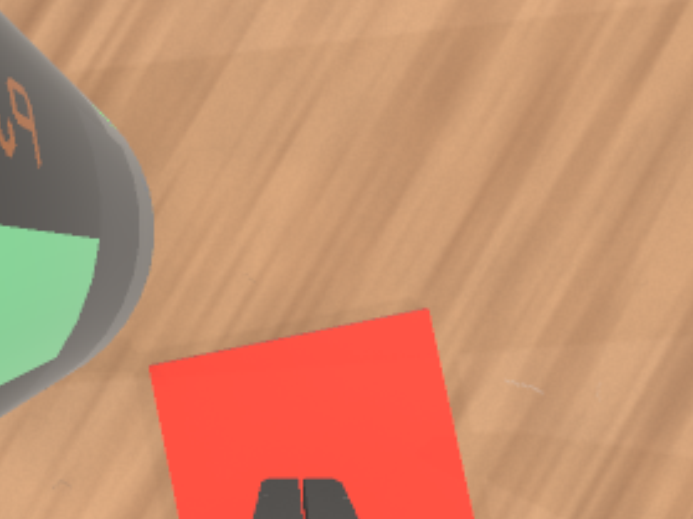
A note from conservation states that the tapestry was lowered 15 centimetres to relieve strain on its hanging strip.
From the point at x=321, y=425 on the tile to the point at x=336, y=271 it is 3 centimetres.
